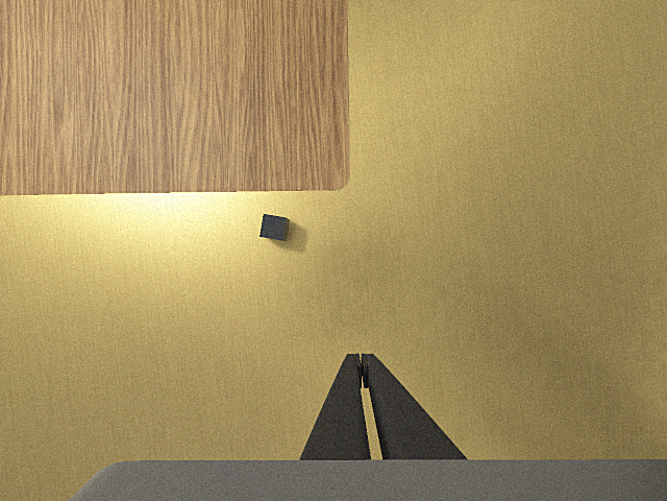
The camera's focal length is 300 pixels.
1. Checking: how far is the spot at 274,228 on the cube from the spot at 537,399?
26.3 cm
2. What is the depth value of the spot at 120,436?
25.6 cm
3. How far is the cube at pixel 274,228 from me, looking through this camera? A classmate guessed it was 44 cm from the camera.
23.6 cm
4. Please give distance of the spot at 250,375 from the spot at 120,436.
12.3 cm
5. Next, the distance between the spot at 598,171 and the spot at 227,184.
31.4 cm
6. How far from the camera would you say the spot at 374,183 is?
25.4 cm
